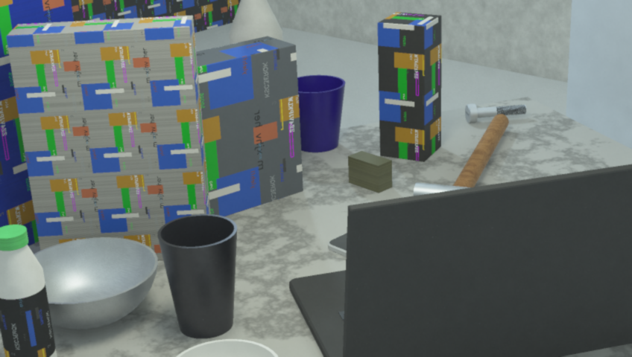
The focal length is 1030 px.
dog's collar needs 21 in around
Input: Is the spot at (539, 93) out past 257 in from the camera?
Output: No.
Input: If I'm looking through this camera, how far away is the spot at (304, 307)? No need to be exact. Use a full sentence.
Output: Relative to the camera, the spot at (304, 307) sits at a depth of 42 in.
